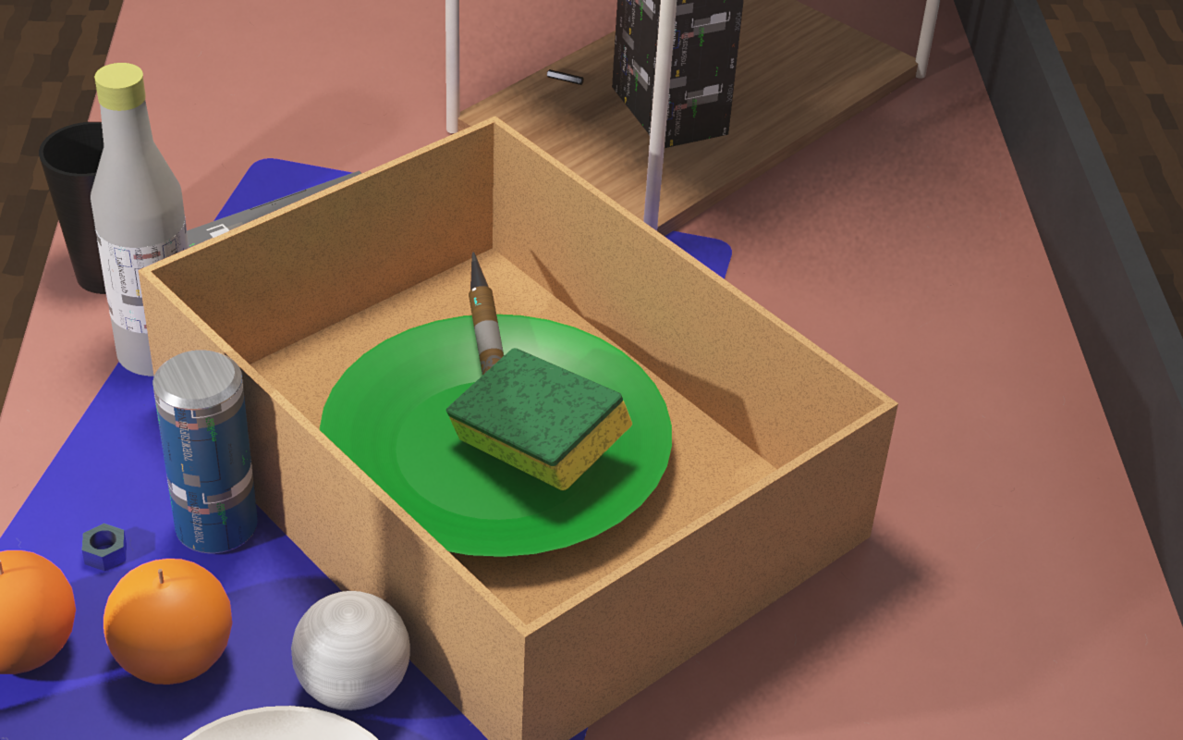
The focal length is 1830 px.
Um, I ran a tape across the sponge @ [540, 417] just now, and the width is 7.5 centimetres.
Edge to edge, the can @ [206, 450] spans 5.2 centimetres.
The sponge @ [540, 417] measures 7.5 centimetres across.
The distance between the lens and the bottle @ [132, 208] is 120.4 centimetres.
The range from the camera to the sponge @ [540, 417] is 119.6 centimetres.
